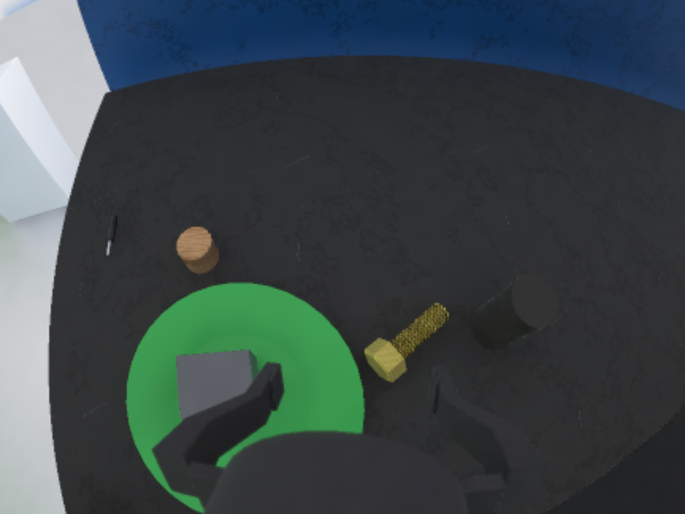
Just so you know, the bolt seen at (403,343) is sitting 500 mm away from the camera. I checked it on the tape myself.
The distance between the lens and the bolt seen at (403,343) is 500 mm.
